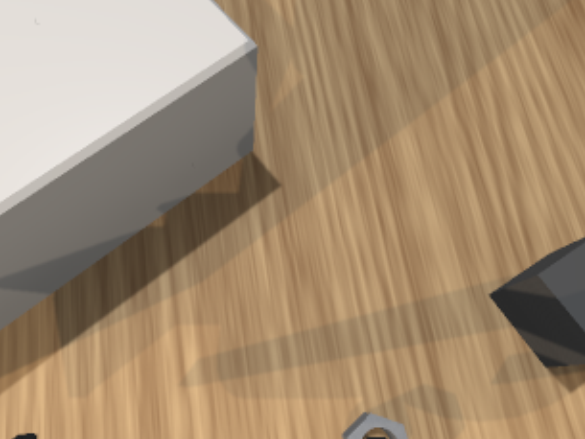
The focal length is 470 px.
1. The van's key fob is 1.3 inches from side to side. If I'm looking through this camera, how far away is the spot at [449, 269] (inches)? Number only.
5
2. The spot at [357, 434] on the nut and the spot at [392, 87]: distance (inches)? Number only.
4
